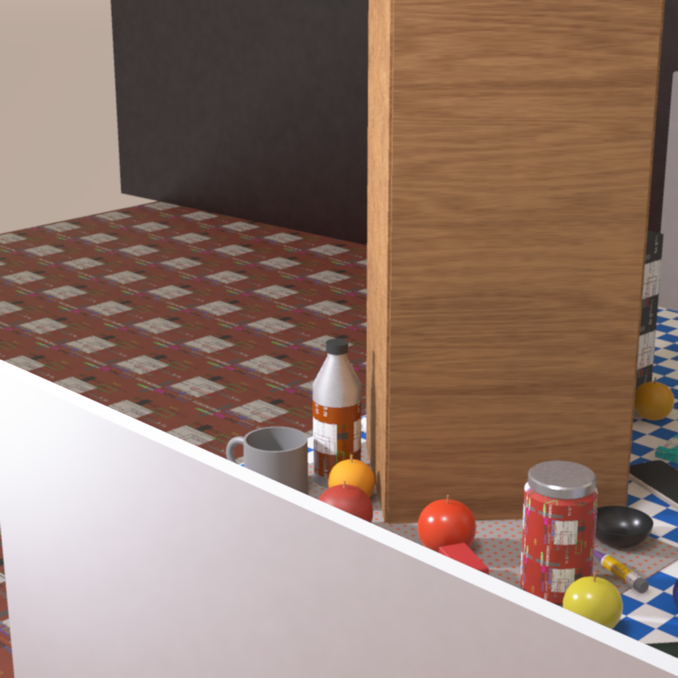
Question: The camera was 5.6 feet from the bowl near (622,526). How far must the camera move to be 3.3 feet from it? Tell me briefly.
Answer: Going by the figure you gave, it's 2.3 feet.

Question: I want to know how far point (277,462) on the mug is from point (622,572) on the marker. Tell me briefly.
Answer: Straight line: 1.5 feet.

